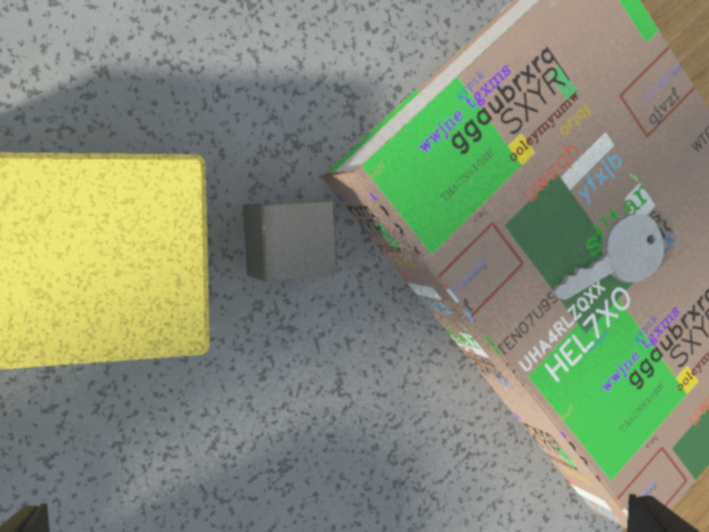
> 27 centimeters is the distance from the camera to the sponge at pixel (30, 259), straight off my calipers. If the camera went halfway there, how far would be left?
13.5 centimeters
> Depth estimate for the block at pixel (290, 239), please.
31.9 centimeters
